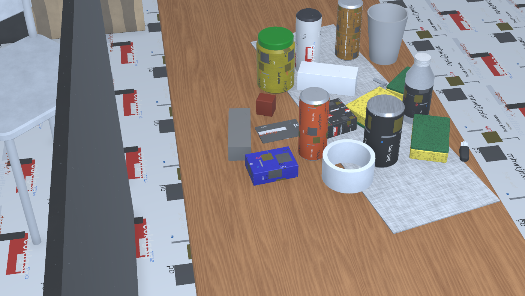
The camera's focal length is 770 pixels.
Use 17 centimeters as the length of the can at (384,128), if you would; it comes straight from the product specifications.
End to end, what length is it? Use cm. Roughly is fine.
17
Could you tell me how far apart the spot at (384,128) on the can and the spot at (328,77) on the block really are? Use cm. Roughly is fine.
33
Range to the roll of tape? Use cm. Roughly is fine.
178
